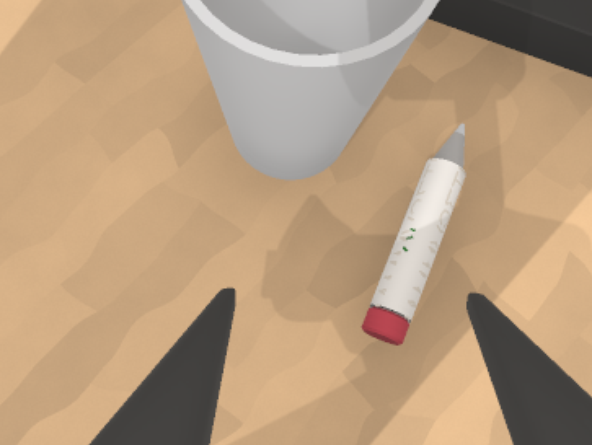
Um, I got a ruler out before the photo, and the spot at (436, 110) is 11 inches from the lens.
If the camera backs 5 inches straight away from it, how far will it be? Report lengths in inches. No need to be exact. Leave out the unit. 16
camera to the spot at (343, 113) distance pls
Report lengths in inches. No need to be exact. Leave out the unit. 8
